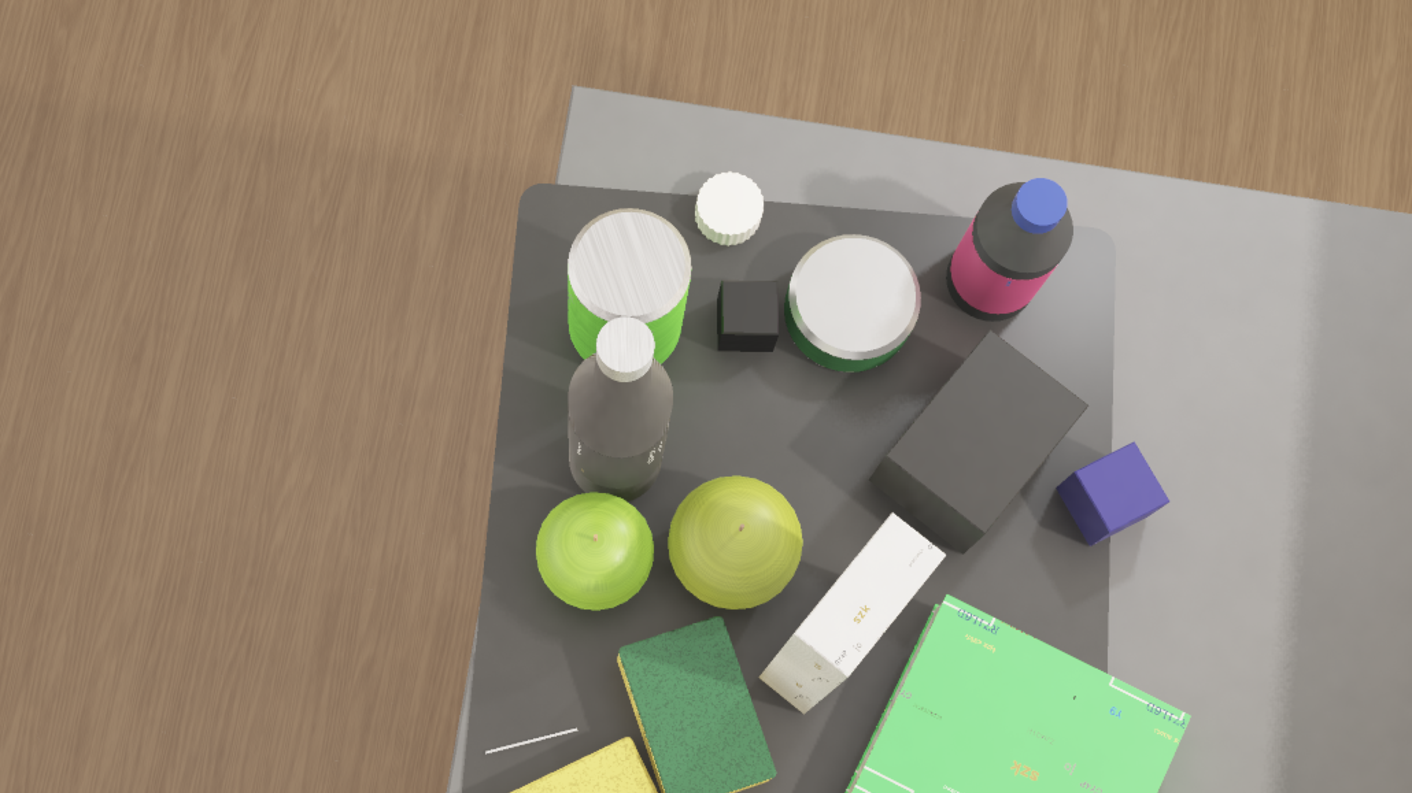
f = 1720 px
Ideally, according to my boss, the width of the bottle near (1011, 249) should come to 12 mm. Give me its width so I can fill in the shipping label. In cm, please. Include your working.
Distance from the camera ≈ 105.0 cm
Edges: (972, 222), (1049, 273)
Size in pixels = sqrt((1049 - 972)^2 + (273 - 222)^2) = 92 px
Physical size = distance from the camera * size in pixels / focal length = 105.0 * 92 / 1720 = 5.6 cm
